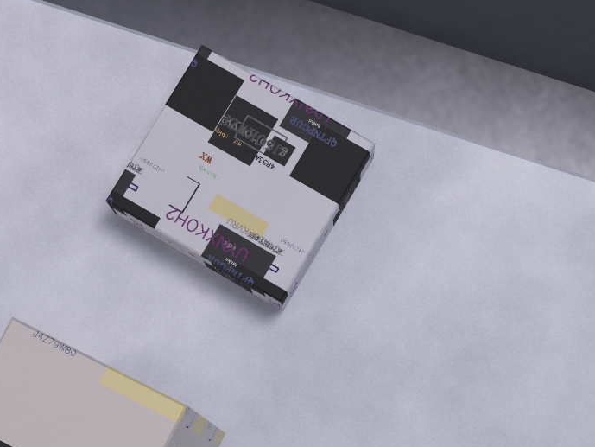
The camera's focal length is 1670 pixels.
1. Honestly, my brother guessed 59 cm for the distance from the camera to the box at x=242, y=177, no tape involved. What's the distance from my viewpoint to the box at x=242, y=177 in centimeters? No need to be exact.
65 cm.
